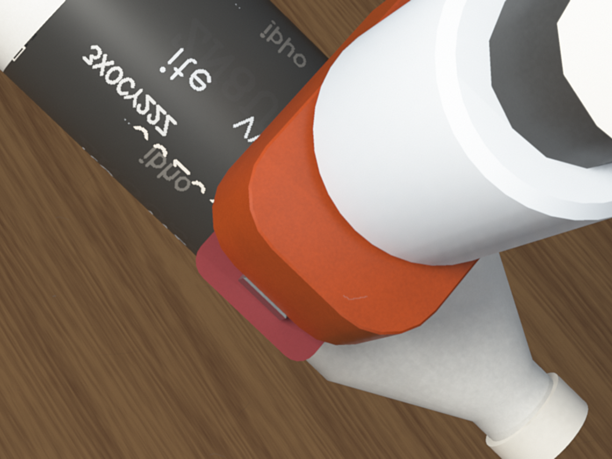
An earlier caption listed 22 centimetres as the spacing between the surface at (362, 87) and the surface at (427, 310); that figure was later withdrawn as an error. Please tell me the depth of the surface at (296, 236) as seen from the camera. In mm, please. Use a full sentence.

Measured from the camera, the surface at (296, 236) is 407 millimeters away.

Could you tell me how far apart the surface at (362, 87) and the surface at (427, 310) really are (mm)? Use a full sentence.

A string stretched from the surface at (362, 87) to the surface at (427, 310) would measure 64 millimeters.

